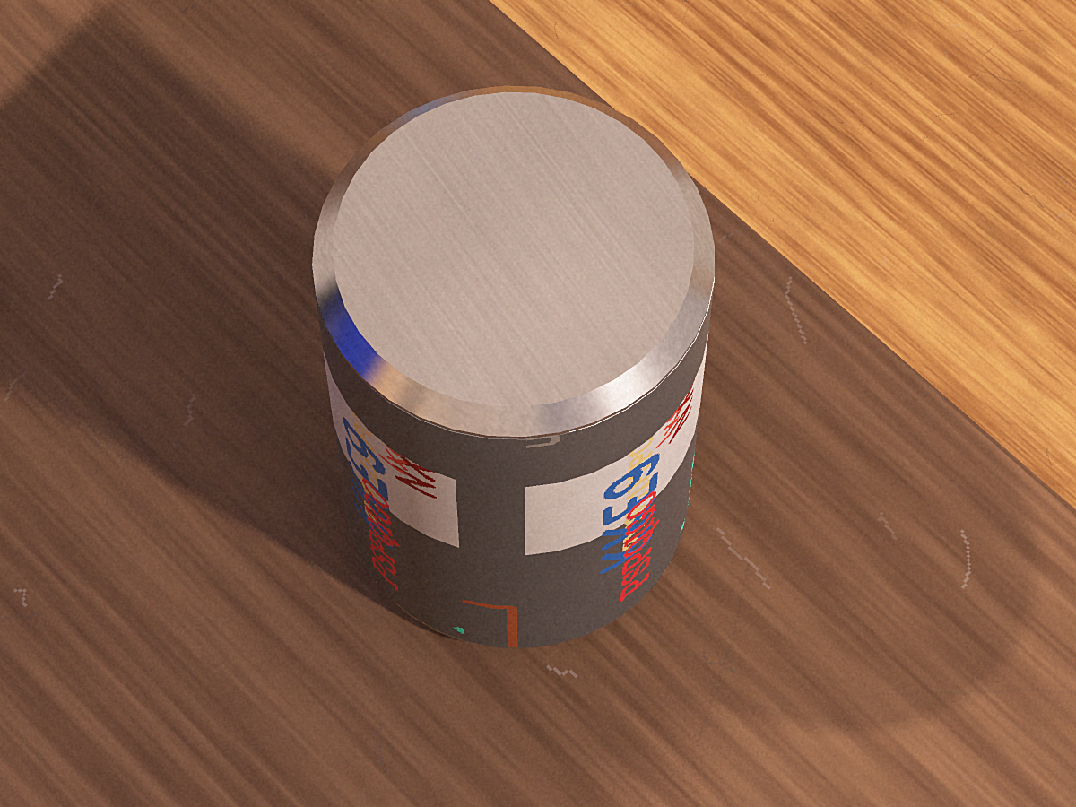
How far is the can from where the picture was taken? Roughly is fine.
0.51 m.
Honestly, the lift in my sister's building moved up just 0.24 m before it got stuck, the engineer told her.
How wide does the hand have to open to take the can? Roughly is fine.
0.07 m.
